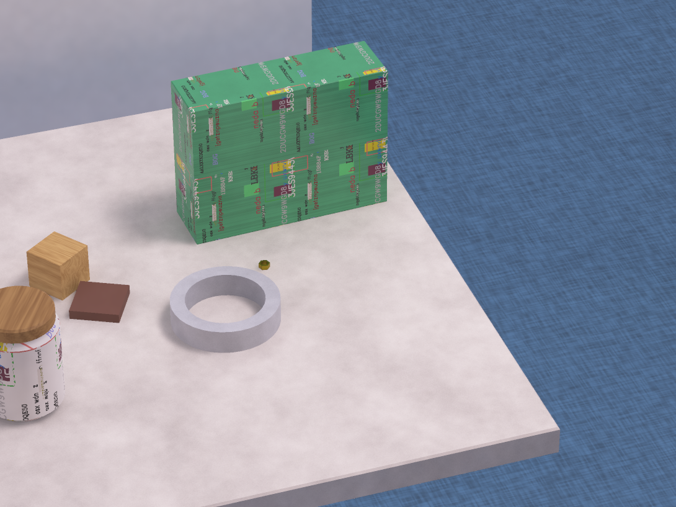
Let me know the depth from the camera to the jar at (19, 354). 2.34 m
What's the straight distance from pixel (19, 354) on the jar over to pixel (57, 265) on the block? 0.19 m
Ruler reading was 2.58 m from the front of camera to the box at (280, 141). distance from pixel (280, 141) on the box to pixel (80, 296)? 0.25 m
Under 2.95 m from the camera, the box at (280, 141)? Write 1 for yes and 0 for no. 1
